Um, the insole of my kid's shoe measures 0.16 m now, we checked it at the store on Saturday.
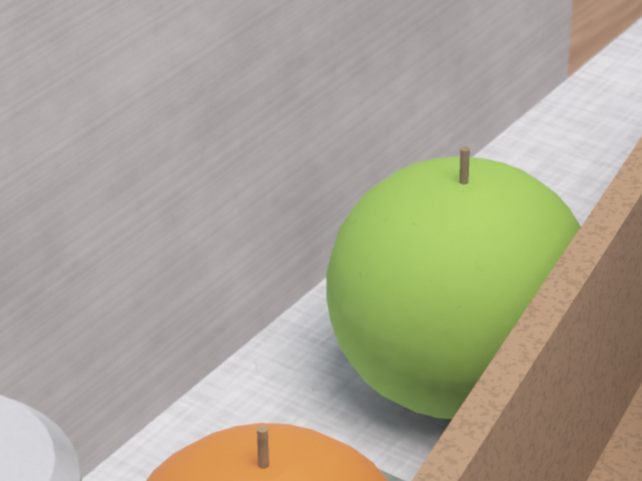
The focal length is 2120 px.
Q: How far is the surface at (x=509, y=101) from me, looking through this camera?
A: 1.161 m.
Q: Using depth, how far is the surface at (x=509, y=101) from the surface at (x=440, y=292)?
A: 0.634 m.
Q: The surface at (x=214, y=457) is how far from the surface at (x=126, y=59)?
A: 0.408 m.
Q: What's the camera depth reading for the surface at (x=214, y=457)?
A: 0.467 m.
